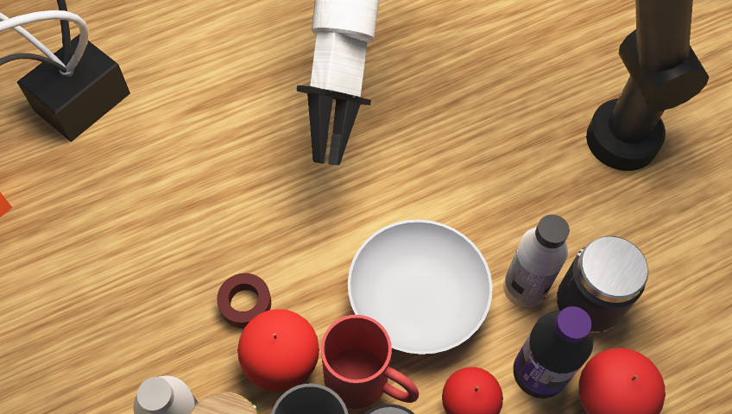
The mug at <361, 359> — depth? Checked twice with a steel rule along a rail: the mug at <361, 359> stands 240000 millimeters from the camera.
About 862 millimeters, going by the photo. Is 240000 millimeters a typo?
